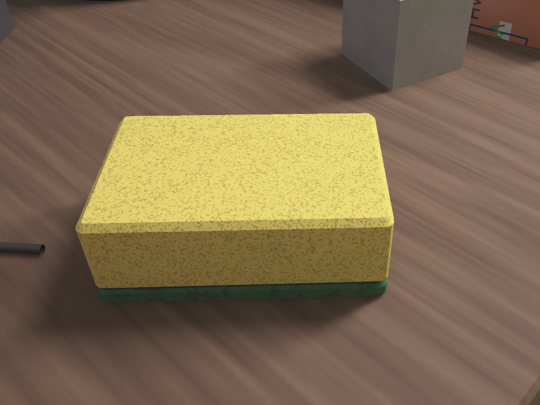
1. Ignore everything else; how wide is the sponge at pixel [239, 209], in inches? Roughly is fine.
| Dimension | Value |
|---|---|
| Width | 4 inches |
4 inches
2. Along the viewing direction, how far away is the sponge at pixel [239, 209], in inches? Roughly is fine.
8 inches
